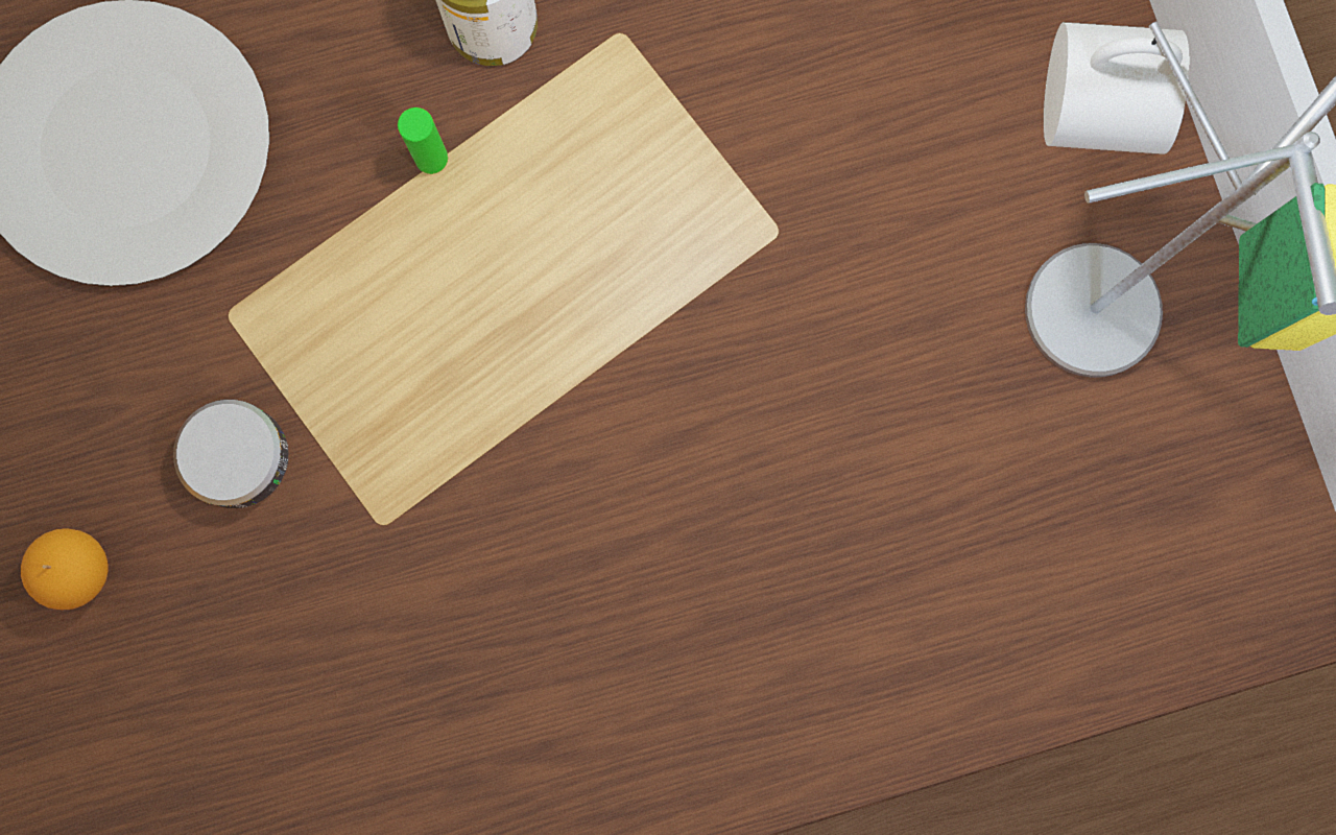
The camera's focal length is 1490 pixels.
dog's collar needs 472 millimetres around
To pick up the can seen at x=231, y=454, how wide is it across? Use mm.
89
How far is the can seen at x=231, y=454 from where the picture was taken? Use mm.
1178
